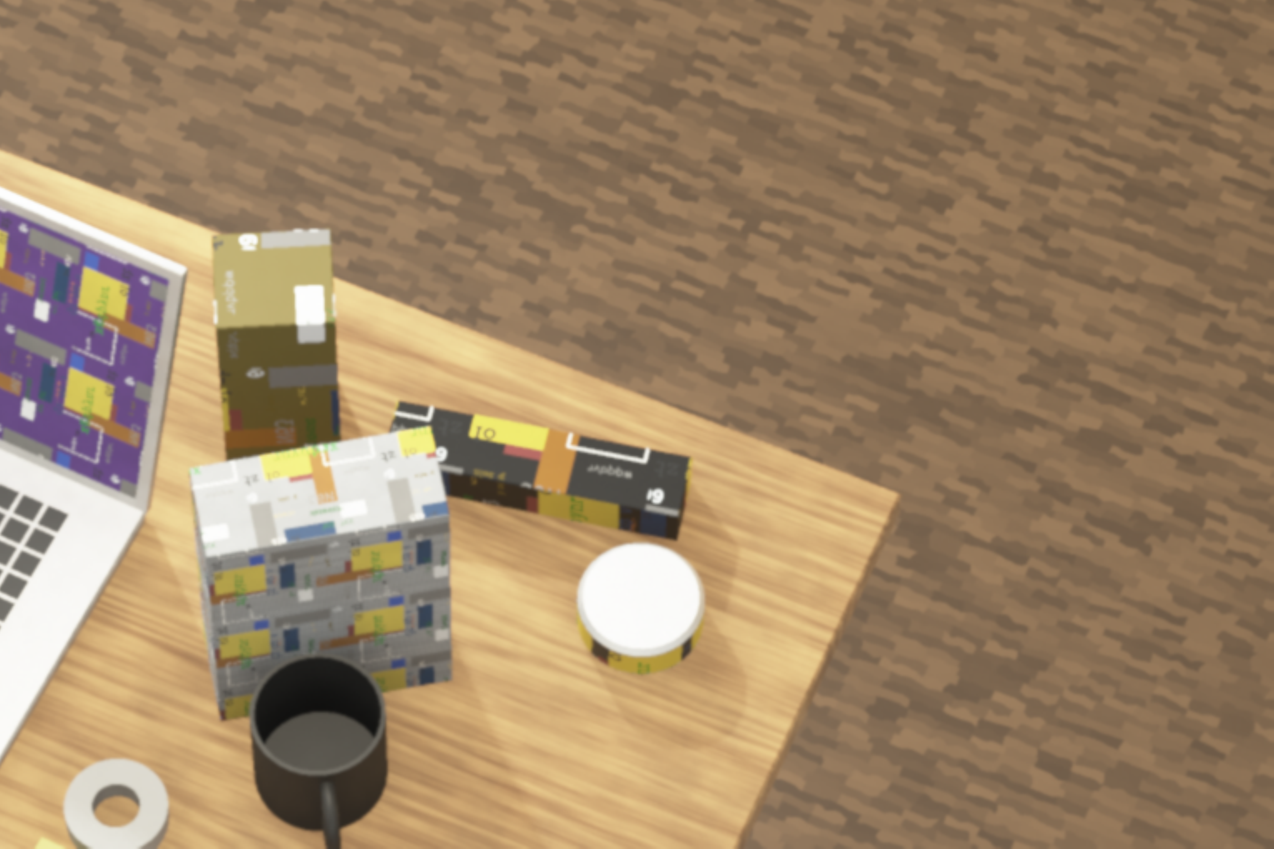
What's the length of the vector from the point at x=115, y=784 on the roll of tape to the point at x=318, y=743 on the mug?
0.14 m
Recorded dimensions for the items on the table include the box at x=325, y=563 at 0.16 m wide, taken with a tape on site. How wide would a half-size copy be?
0.08 m
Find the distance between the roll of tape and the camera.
3.98 m
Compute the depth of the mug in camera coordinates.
4.01 m
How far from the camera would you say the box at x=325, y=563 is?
3.86 m
